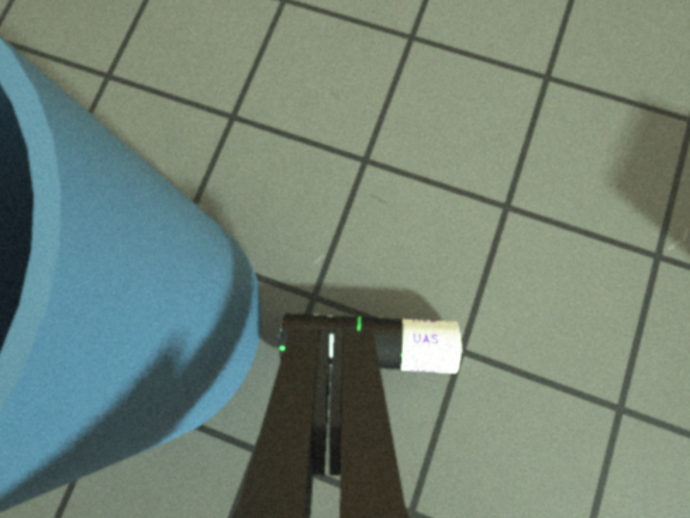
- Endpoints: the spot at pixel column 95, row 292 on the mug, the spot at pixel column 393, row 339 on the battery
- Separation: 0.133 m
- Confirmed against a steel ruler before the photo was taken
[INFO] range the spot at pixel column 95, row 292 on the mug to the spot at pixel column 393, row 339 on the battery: 0.133 m.
